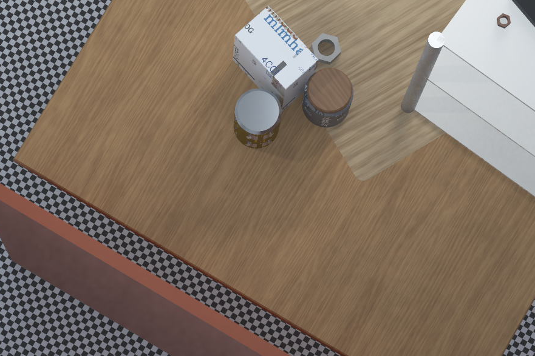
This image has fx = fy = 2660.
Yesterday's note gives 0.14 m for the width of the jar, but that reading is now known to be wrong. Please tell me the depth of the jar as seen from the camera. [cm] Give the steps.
True size ≈ 6.7 cm
Opposite edges: (304, 90), (350, 104)
Size in the image = sqrt((350 - 304)^2 + (104 - 90)^2) = 48 px
Depth = focal length * true size / size in the image = 2660 * 6.7 / 48 = 371.3 cm
